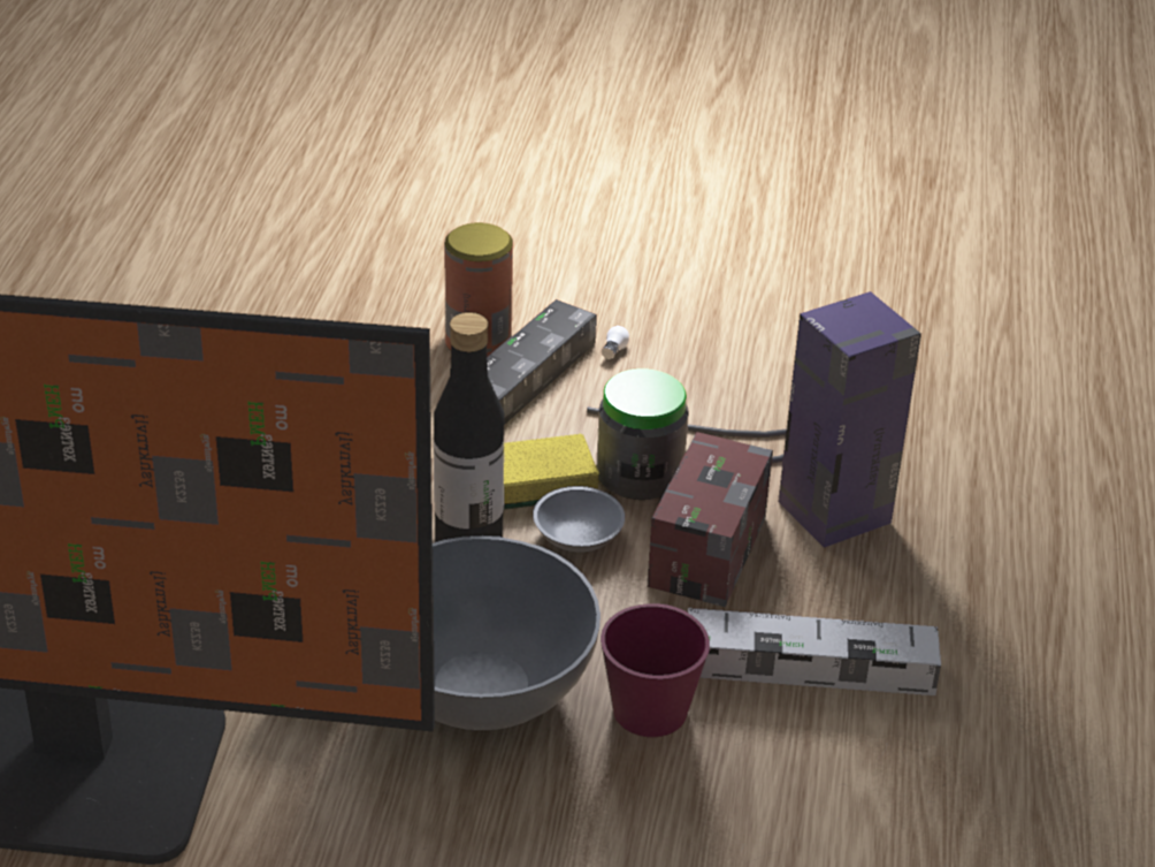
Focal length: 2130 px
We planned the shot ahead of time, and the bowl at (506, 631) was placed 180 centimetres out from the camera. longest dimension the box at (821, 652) approximately 19 centimetres
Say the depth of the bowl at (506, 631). 180 centimetres
